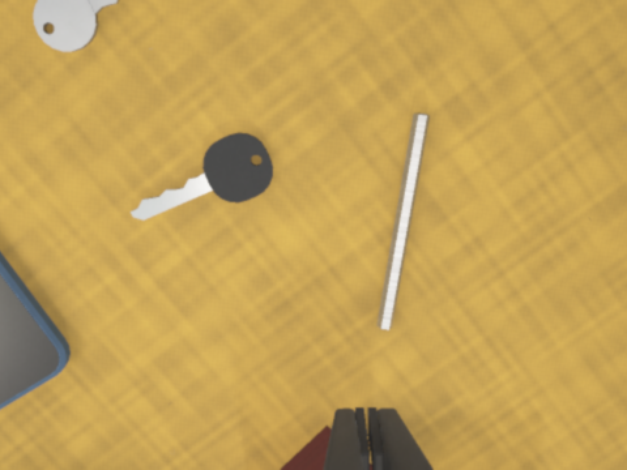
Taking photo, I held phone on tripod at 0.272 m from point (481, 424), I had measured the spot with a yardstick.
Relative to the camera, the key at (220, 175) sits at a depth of 0.246 m.
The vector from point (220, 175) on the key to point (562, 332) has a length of 0.138 m.
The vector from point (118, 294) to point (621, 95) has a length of 0.19 m.
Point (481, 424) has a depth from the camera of 0.272 m.
